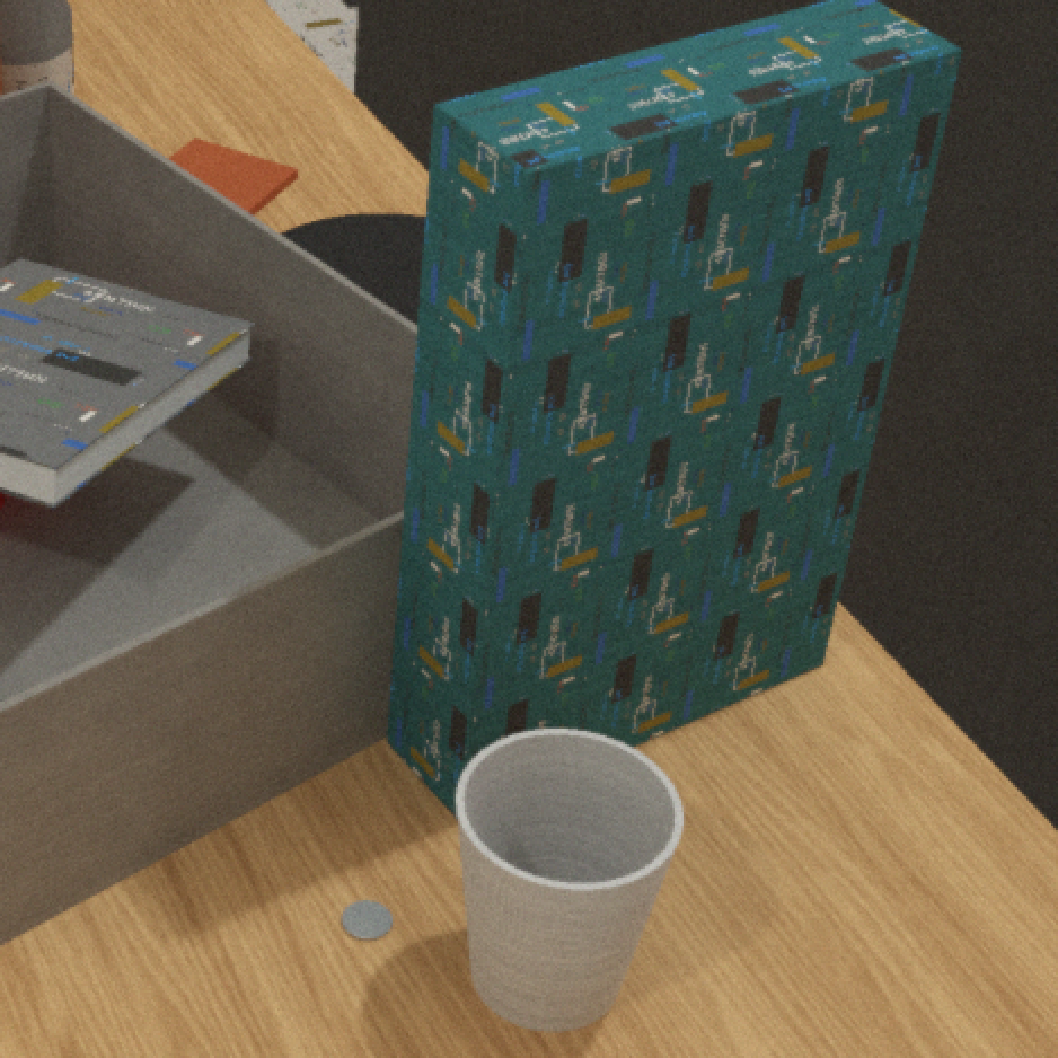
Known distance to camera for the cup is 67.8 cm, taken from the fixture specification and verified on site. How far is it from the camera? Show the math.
Depth ≈ 67.8 cm (from the question)
Answer: 67.8 cm
